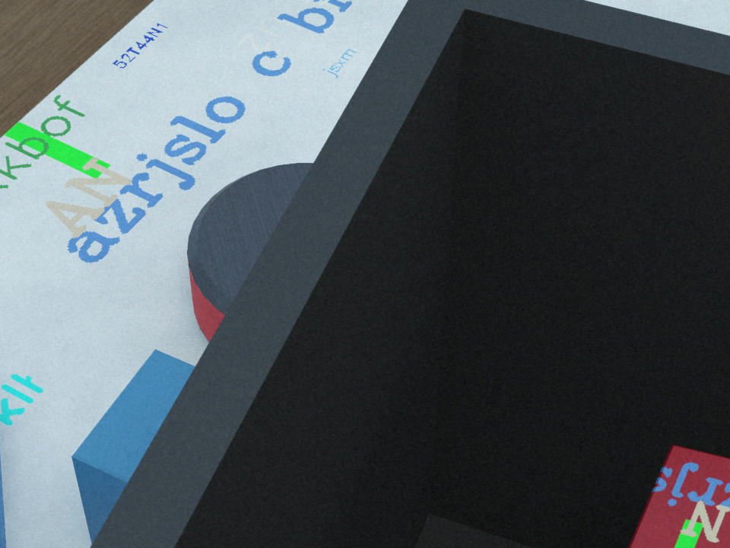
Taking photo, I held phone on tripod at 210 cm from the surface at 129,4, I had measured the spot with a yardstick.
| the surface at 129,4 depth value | 210 cm |
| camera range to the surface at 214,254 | 59 cm |
